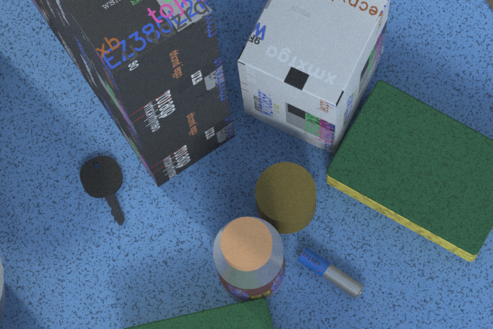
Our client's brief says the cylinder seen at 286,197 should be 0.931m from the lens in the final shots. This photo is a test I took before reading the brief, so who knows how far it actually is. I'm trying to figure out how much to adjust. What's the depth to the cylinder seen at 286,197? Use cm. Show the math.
Actual span ≈ 3.7 cm
Endpoints: (255, 198), (315, 198)
Span in the image = 315 - 255 = 60 px
Focal length ≈ 1810 px
Distance = focal length * actual span / span in the image = 1810 * 3.7 / 60 = 111.6 cm
